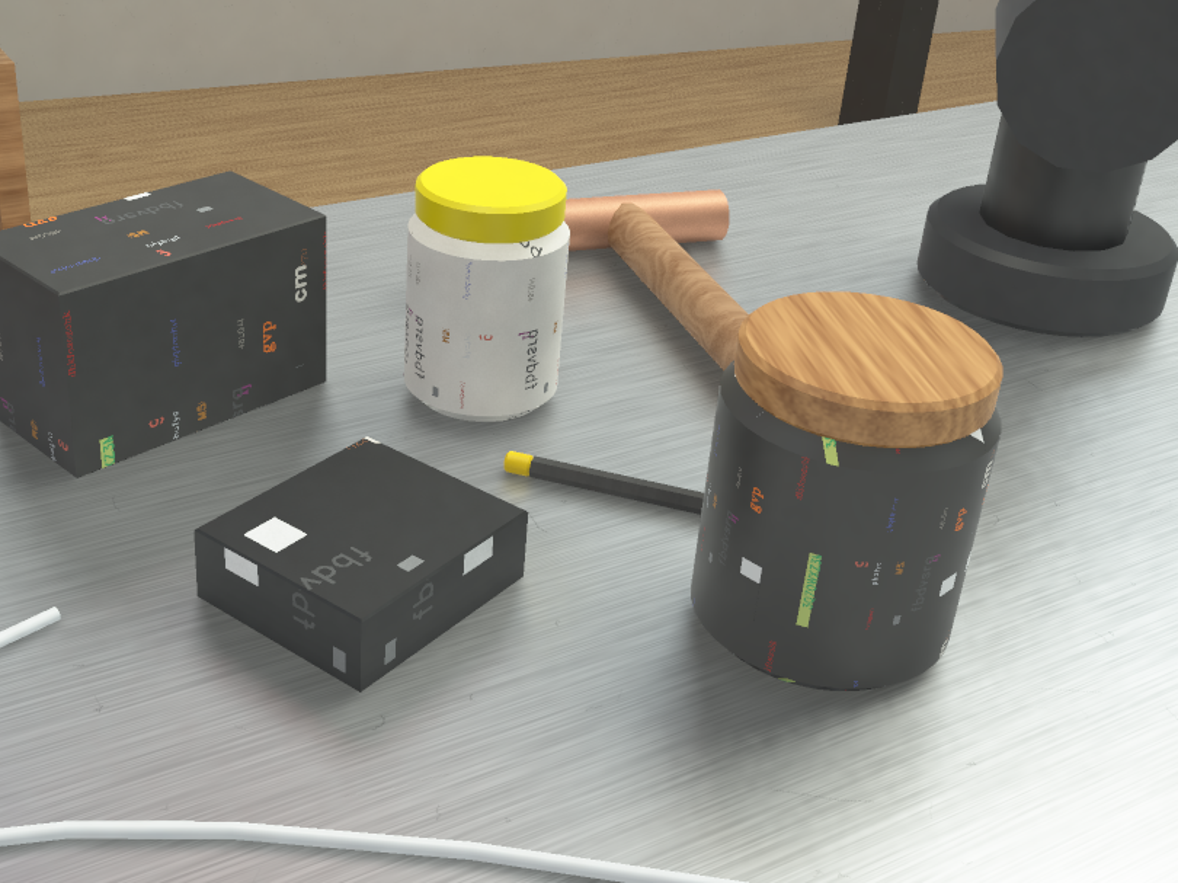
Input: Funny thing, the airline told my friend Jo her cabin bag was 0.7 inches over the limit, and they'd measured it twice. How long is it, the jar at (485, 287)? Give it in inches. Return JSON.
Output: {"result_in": 4.2}
